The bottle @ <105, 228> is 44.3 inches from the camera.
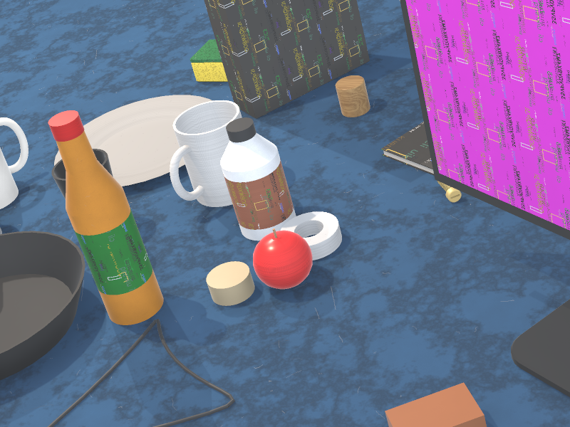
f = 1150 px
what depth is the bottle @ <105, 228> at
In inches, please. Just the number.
44.3
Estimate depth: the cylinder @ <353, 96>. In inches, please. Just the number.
56.4
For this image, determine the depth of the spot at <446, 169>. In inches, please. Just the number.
42.8
